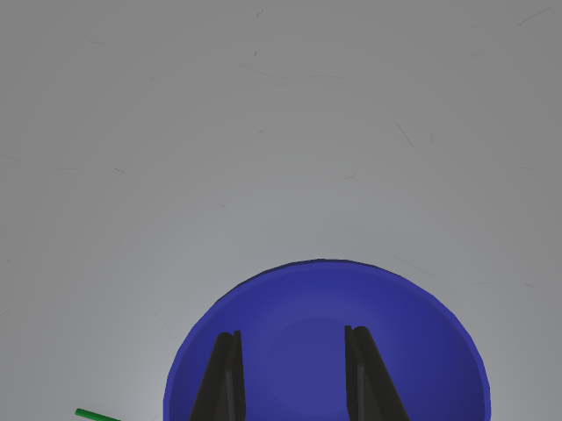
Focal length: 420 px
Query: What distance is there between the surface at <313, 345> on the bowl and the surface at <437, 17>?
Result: ~19.3 cm
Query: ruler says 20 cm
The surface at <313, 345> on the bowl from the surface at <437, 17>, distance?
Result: 20 cm
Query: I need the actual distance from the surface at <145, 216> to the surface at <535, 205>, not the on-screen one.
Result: ~22.8 cm
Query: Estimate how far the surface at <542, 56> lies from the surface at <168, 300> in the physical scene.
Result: ~25.5 cm
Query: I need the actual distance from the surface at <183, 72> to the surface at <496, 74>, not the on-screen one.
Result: ~17.4 cm
